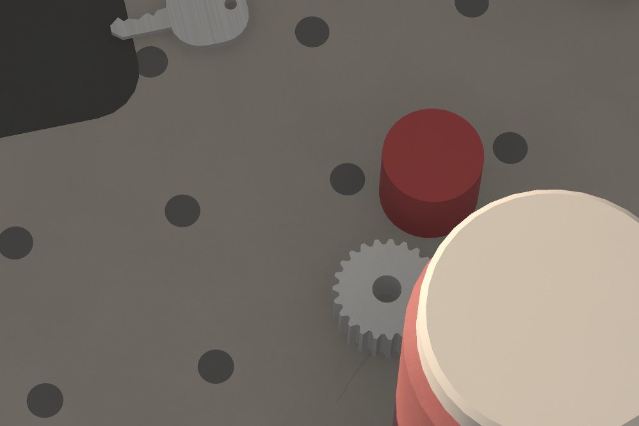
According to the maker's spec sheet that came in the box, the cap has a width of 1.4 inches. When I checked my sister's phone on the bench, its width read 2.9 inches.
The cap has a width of 1.4 inches.
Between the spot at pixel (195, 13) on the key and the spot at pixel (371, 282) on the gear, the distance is 5.1 inches.
